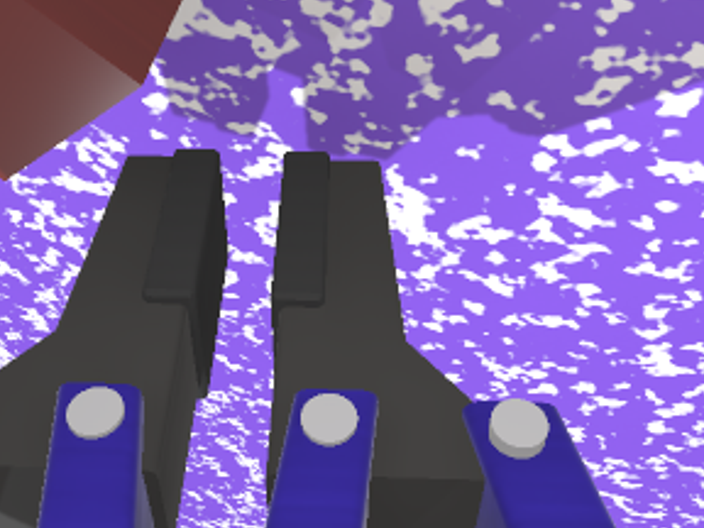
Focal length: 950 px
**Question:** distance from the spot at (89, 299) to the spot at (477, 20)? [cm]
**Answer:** Straight-line distance, the spot at (89, 299) to the spot at (477, 20): 4.7 centimetres.

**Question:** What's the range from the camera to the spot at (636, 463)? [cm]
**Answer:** The spot at (636, 463) has a depth from the camera of 17.9 centimetres.

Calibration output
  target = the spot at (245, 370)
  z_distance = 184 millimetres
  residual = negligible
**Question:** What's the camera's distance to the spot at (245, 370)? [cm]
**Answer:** Relative to the camera, the spot at (245, 370) sits at a depth of 18.4 centimetres.

